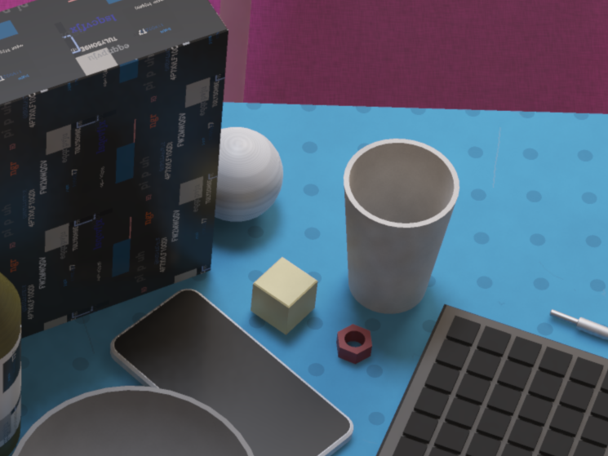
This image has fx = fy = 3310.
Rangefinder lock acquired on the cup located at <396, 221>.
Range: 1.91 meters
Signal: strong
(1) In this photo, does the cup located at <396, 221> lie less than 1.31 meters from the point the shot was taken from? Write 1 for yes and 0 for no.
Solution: 0
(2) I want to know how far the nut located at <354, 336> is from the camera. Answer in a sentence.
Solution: The scene depth at the nut located at <354, 336> is 1.89 meters.
